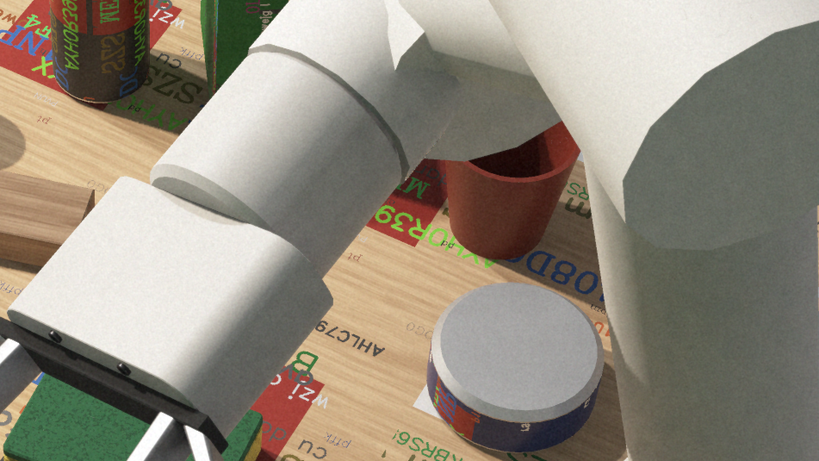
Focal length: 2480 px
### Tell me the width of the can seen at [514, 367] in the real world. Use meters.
About 0.08 m.

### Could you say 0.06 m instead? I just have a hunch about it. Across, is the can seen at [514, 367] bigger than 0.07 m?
yes

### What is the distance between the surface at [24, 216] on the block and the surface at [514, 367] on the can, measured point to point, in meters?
I'd say 0.26 m.

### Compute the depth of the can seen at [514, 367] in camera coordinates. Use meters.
Estimated at 1.21 m.

